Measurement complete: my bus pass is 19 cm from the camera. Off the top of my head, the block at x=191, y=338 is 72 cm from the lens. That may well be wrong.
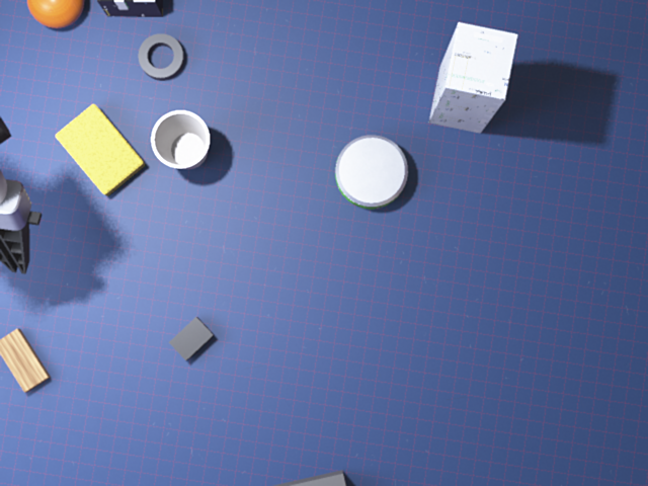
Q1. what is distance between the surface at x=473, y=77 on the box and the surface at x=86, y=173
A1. About 48 cm apart.

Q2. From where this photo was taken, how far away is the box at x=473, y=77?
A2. Around 133 cm.

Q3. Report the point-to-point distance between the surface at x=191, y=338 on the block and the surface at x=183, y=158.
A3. 22 cm or so.

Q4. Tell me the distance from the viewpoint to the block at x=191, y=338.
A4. Close to 150 cm.

